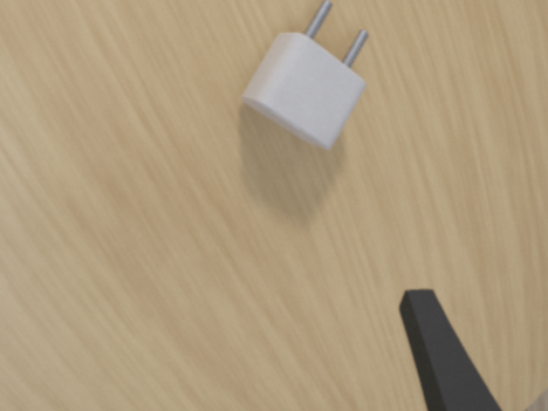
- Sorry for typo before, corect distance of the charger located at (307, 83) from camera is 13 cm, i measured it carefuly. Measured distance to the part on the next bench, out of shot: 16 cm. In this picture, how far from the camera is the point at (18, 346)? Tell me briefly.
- The point at (18, 346) has a depth from the camera of 13 cm.
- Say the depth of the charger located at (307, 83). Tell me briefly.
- The camera is separated from the charger located at (307, 83) by 13 cm.
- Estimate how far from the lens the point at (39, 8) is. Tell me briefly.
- The z-distance from the camera to the point at (39, 8) is 11 cm.
